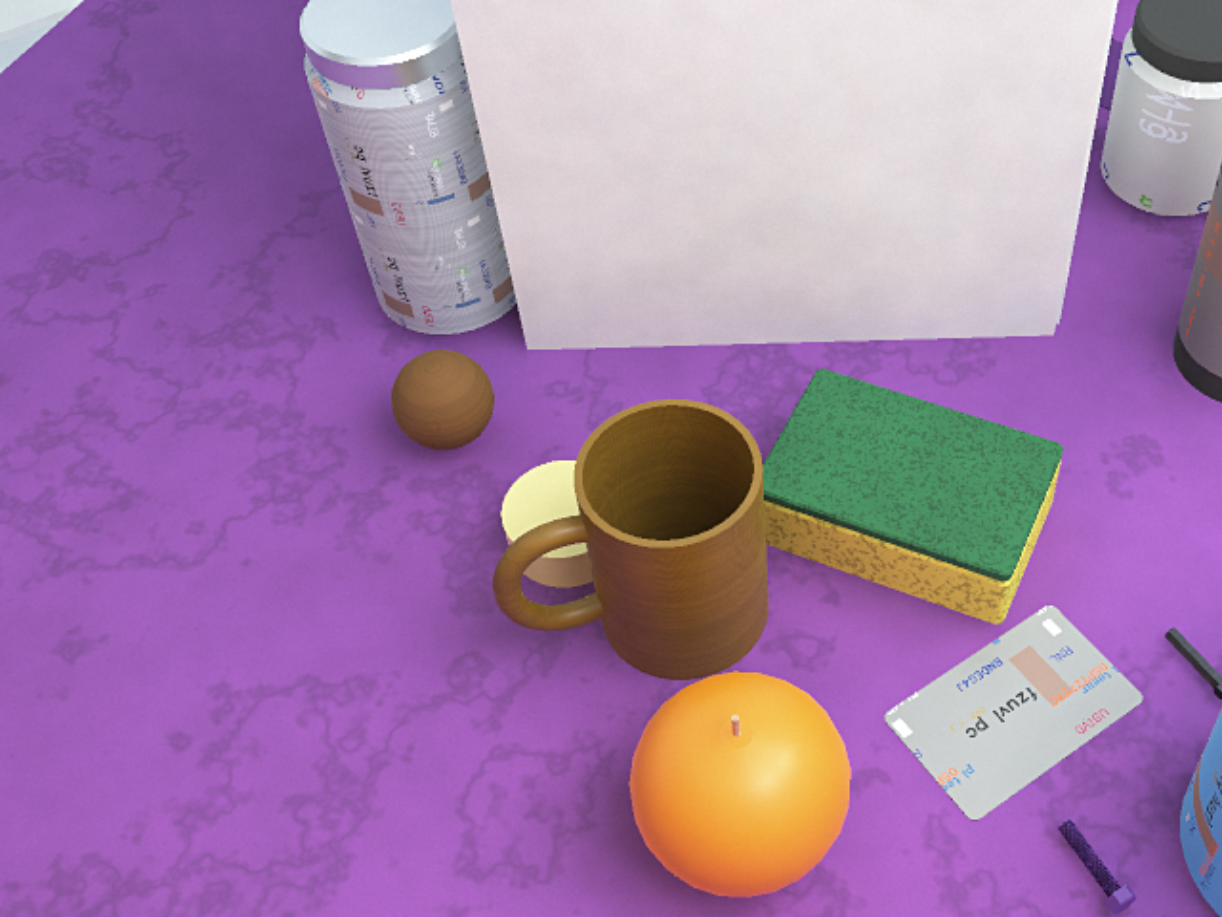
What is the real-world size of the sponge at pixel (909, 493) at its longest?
11.1 cm
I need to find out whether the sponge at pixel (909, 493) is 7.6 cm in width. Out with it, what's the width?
7.8 cm
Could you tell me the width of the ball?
4.1 cm
